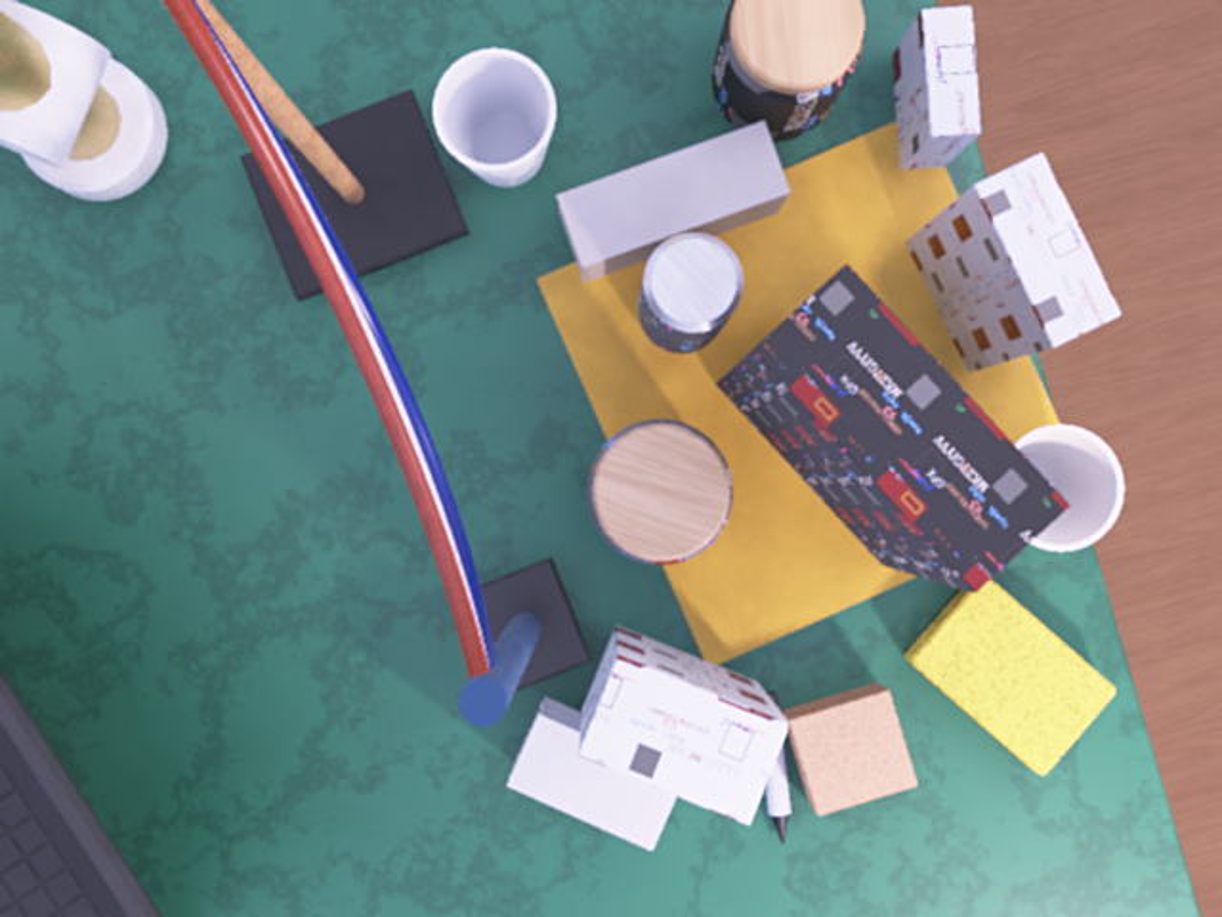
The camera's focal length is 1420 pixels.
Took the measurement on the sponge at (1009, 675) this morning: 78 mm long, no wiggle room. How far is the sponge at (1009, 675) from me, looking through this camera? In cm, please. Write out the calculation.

Physical span = 7.8 cm (as stated)
Endpoints: (940, 612), (1078, 733)
Apparent span = sqrt((1078 - 940)**2 + (733 - 612)**2) = 184 px
Distance from the camera = focal length * physical span / apparent span = 1420 * 7.8 / 184 = 60.2 cm
